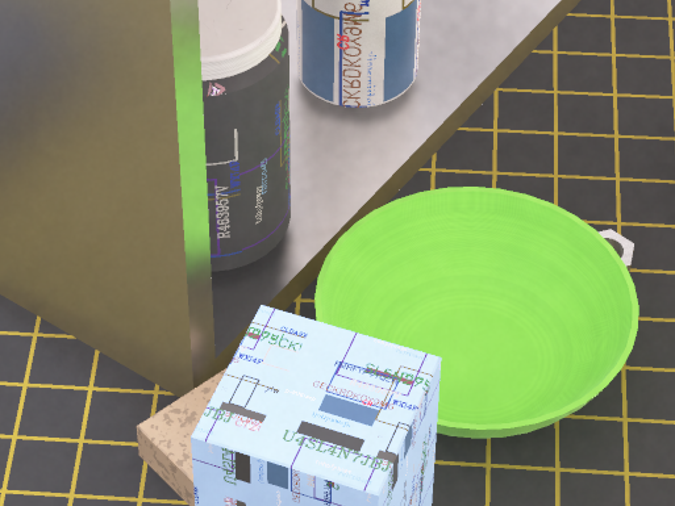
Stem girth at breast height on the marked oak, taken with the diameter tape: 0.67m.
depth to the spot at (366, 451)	0.821m
